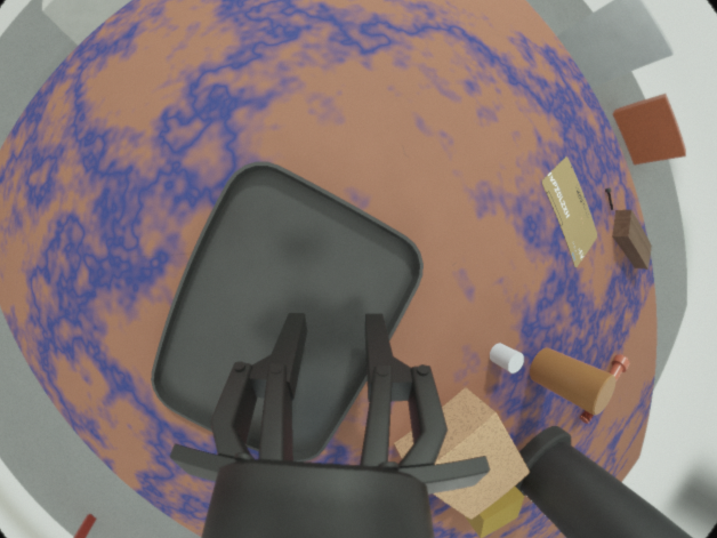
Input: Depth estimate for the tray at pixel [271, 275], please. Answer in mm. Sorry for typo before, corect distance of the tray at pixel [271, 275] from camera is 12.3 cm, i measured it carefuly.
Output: 123
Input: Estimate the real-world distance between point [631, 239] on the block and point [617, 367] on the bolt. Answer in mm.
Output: 135
